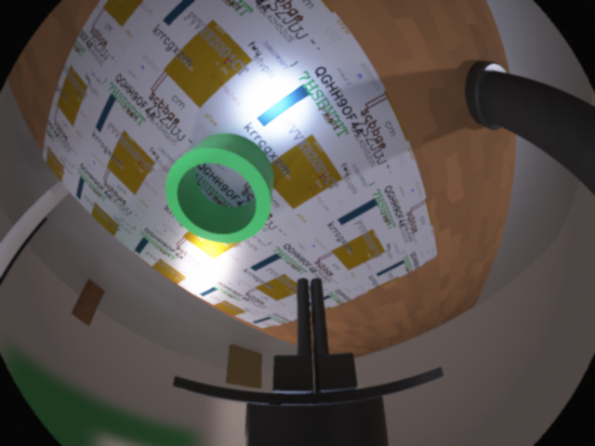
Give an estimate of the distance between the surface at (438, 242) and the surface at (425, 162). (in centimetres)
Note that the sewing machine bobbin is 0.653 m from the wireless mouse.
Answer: Straight line: 16.7 cm.
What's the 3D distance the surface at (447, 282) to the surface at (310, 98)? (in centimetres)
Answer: Somewhere around 50.8 cm.
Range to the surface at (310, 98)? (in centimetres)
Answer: Roughly 16 cm.
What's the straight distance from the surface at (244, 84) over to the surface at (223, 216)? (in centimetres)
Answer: Estimated: 14 cm.
